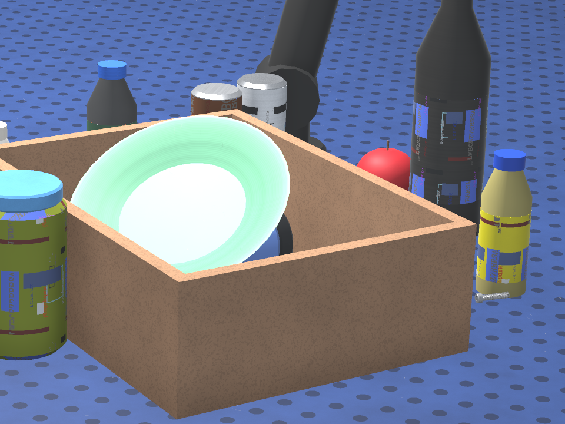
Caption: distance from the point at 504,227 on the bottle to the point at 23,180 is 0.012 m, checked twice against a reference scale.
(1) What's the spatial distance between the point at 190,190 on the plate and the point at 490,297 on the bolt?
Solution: 0.3 m.
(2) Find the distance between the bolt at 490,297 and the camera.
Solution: 1.96 m.
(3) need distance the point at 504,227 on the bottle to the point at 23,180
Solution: It looks closer to 0.46 m, so I'd double-check that 0.012 m.
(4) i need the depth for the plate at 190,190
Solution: 1.95 m.
